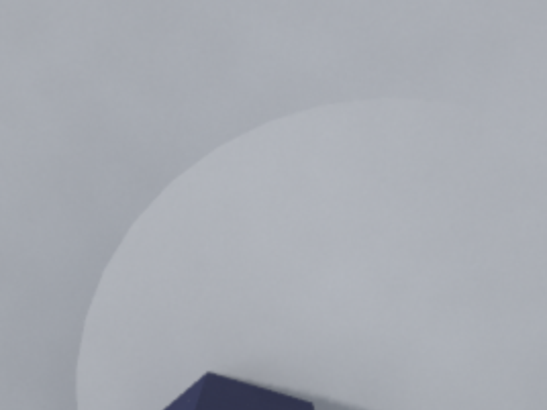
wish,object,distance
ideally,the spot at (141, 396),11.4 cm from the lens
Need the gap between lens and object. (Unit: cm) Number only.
15.1
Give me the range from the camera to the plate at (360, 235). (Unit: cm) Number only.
14.3
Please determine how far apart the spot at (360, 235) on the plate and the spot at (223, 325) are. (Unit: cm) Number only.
3.2
